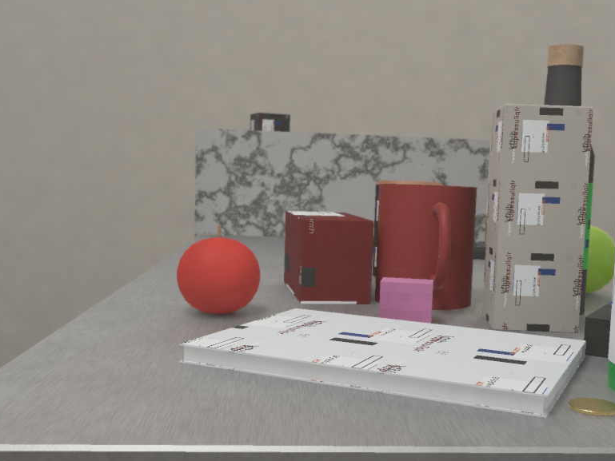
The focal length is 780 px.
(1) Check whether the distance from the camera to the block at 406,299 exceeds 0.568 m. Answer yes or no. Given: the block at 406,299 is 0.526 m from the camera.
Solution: No.
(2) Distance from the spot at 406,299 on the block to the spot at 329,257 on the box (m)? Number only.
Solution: 0.095
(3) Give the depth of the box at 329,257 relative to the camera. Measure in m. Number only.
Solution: 0.602
